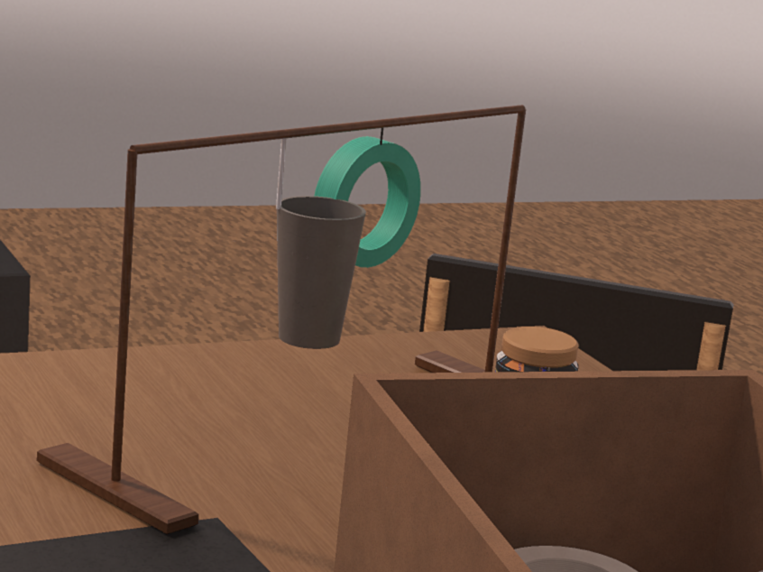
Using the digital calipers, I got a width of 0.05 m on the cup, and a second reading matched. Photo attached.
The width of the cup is 0.05 m.
